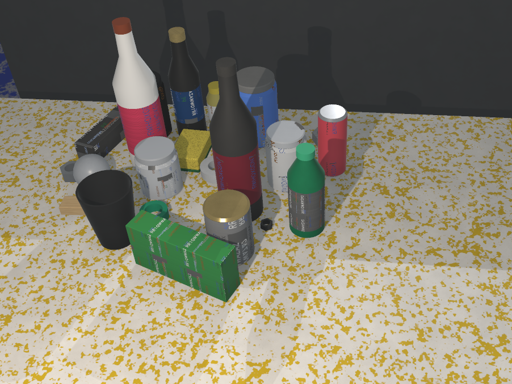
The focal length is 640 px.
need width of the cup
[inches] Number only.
3.1

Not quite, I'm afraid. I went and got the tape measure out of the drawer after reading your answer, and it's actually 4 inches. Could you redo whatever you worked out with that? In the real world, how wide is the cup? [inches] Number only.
4

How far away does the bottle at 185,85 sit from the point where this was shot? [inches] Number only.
61.8

